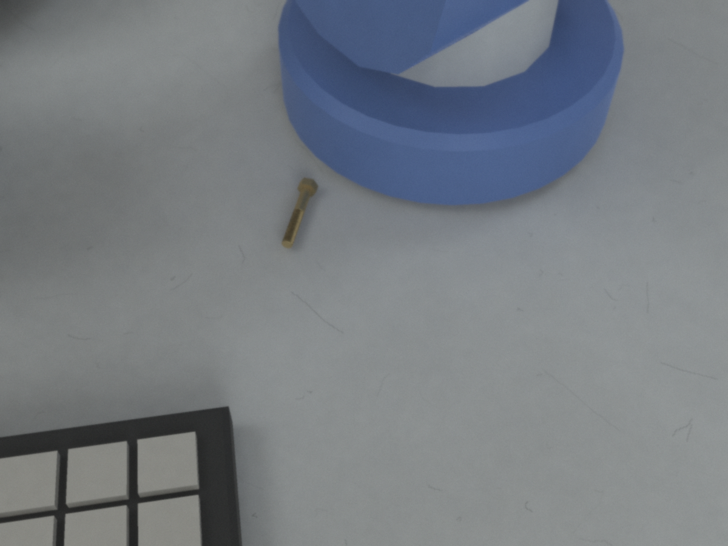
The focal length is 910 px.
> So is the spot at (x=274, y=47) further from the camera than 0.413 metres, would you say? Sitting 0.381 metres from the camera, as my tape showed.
no
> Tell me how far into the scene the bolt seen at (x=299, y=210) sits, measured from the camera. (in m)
around 0.32 metres
